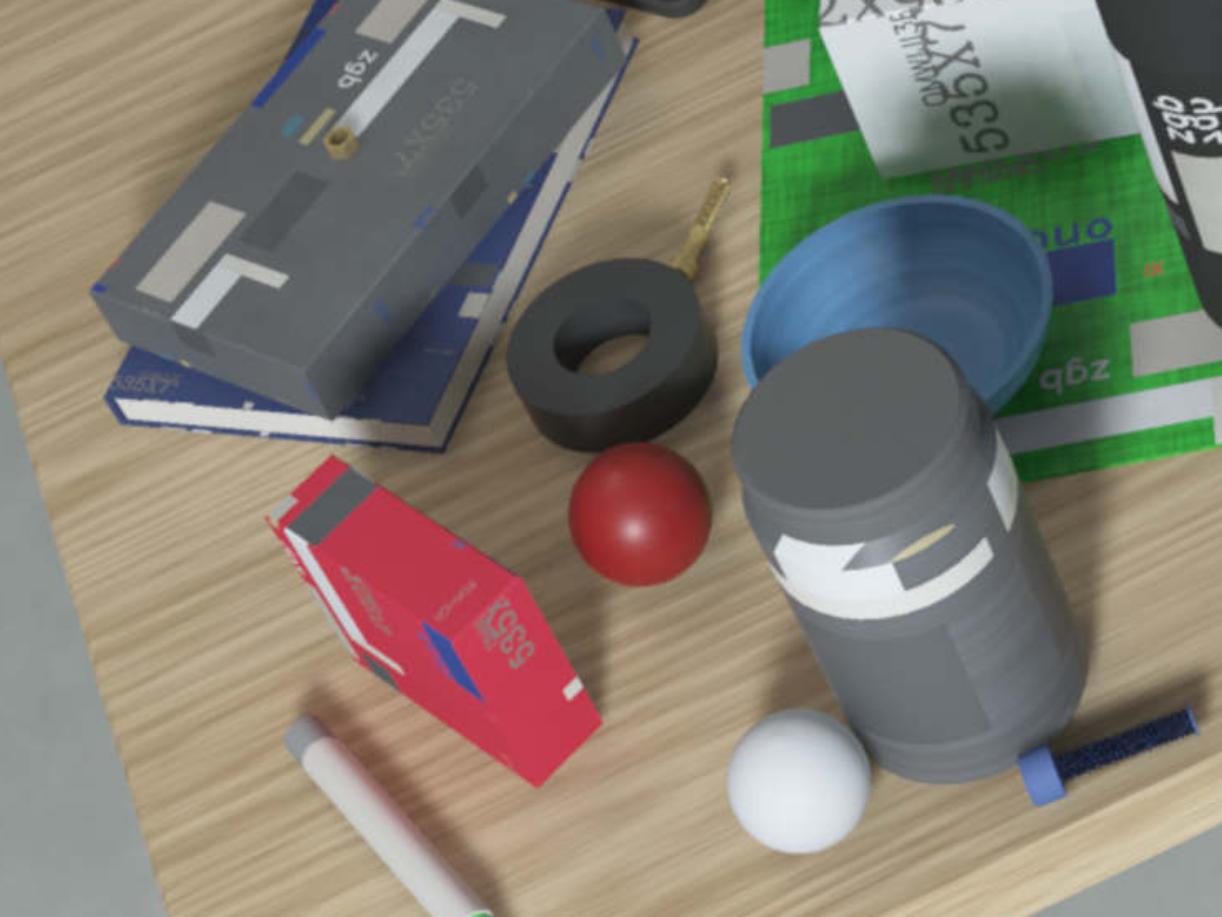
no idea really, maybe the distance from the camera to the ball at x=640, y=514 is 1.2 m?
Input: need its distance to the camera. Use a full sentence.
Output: Along the camera's viewing axis, the ball at x=640, y=514 is 1.23 m out.
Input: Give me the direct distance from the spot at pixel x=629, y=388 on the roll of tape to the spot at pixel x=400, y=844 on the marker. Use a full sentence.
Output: The straight-line distance between the spot at pixel x=629, y=388 on the roll of tape and the spot at pixel x=400, y=844 on the marker is 0.17 m.
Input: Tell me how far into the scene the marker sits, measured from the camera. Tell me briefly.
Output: The marker is at a depth of 1.21 m.
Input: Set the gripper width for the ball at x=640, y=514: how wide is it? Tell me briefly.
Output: For the ball at x=640, y=514, the width is 0.04 m.
